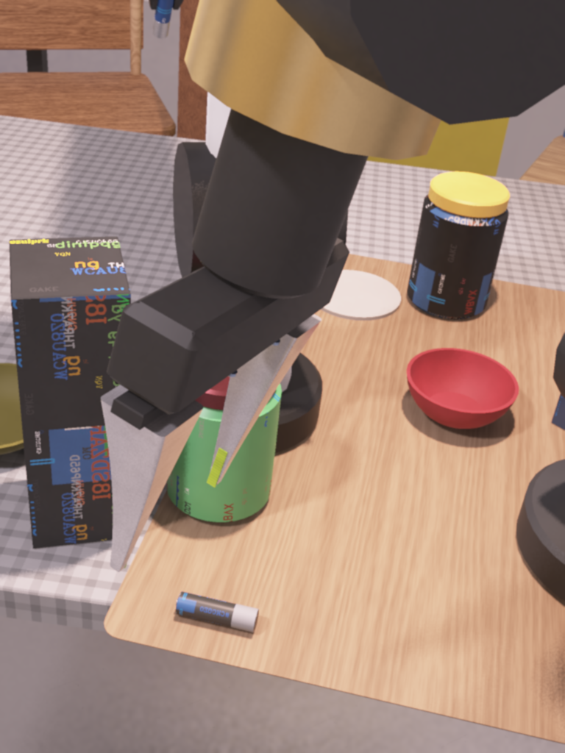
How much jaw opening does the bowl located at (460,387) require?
Approximately 89 millimeters.
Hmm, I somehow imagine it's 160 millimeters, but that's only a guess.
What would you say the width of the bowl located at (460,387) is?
I'd estimate 89 millimeters.
